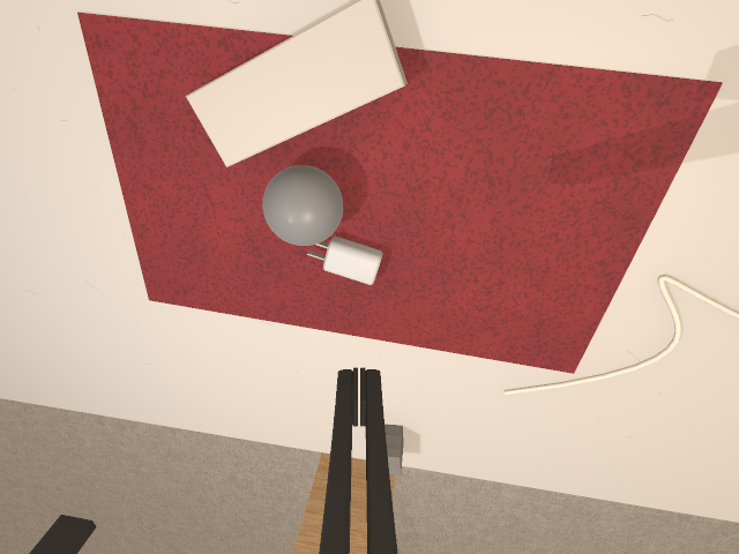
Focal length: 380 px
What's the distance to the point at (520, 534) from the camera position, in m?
About 1.775 m
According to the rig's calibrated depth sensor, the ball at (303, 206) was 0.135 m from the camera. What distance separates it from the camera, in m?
0.135 m
